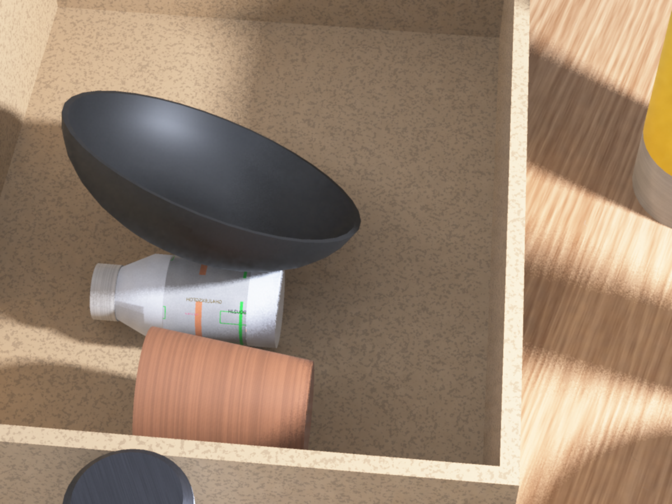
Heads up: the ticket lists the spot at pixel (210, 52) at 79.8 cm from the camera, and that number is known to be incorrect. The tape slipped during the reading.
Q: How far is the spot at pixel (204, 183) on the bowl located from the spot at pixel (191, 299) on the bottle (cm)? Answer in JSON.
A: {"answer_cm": 9.3}
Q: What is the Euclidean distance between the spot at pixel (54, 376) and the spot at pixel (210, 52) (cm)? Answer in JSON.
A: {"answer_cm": 25.4}
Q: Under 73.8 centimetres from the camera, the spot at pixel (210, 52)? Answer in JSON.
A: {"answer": false}
